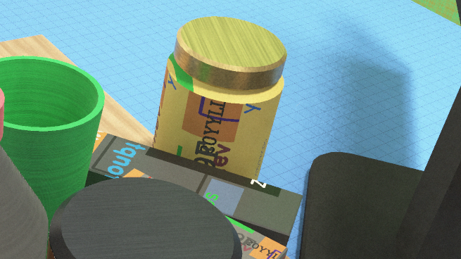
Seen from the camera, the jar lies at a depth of 44.9 cm.
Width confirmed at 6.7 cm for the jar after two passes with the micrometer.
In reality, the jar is 6.7 cm wide.
